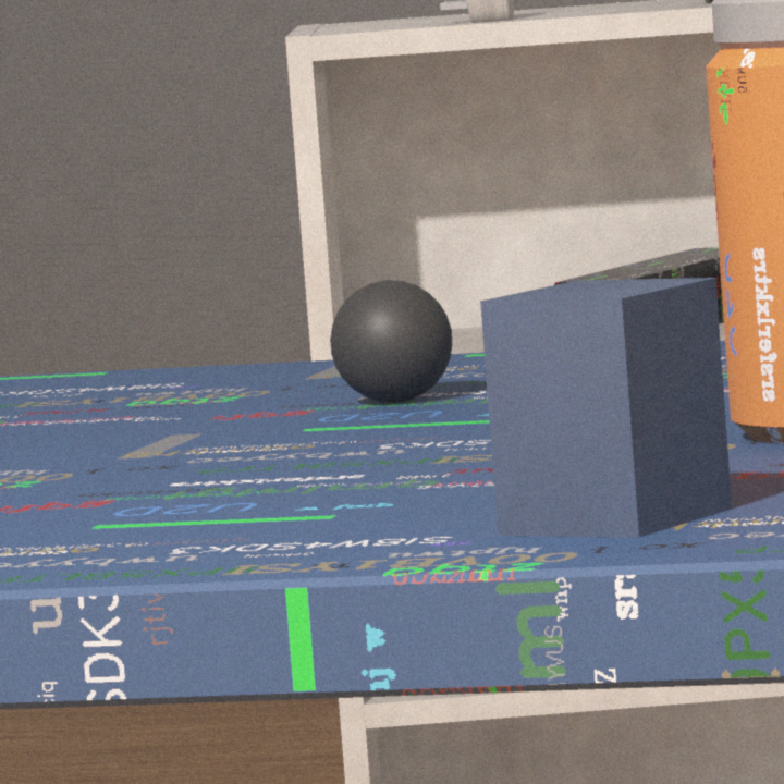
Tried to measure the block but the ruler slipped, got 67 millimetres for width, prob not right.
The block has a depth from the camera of 1193 millimetres.
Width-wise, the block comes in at 62 millimetres.
